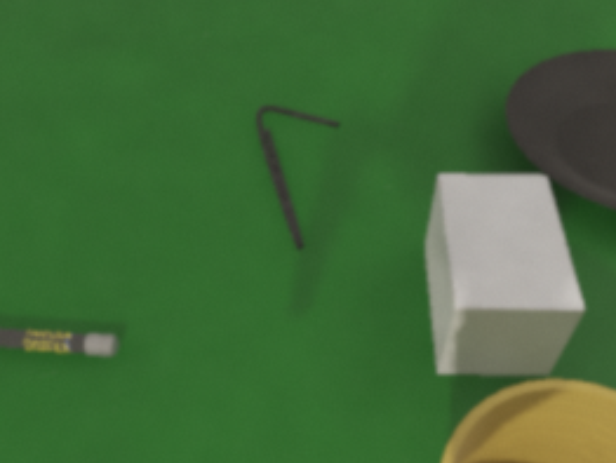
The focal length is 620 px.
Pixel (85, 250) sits 349 millimetres from the camera.
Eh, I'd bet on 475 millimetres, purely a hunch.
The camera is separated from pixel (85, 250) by 349 millimetres.
